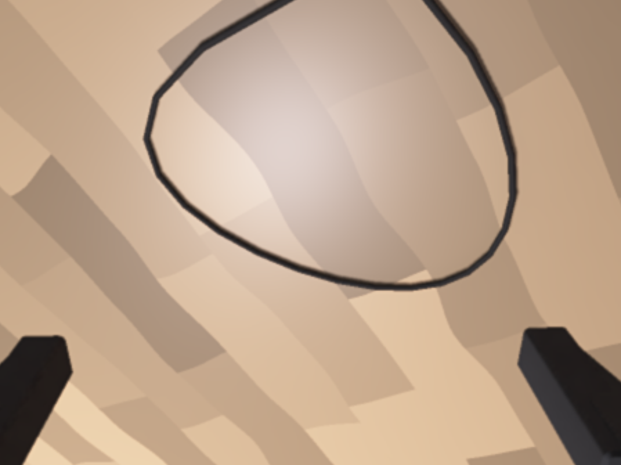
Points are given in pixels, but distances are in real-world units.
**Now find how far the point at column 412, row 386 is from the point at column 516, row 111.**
175 millimetres

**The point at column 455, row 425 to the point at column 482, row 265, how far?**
128 millimetres

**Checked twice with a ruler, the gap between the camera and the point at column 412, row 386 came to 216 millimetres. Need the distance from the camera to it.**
216 millimetres

